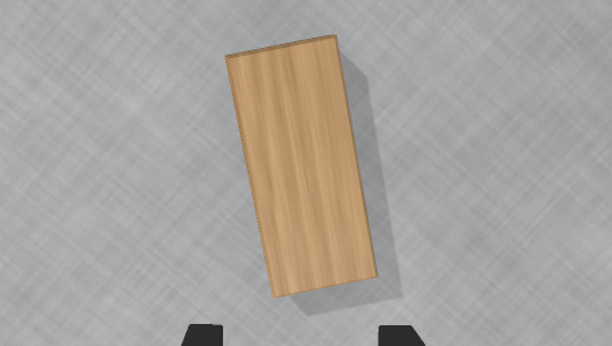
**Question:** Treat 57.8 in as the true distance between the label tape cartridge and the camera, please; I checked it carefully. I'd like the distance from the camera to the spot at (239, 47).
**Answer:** Around 9 in.

